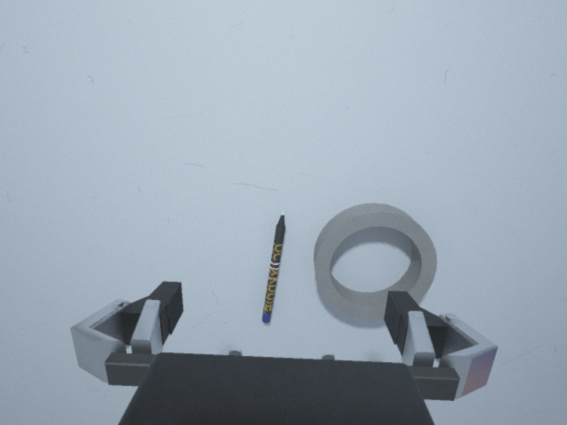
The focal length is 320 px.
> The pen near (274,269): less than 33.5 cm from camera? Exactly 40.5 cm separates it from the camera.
Nope
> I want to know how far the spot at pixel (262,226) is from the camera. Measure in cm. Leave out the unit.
39.9
